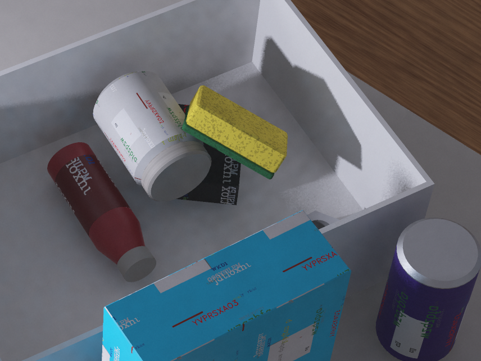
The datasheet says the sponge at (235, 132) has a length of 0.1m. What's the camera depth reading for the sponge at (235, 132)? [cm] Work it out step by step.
True span = 10.0 cm (your figure)
Endpoints: (189, 105), (283, 159)
Span in the image = sqrt((283 - 189)**2 + (159 - 105)**2) = 108 px
Focal length ~ 1800 px
Distance = focal length * true span / span in the image = 1800 * 10.0 / 108 = 166.7 cm
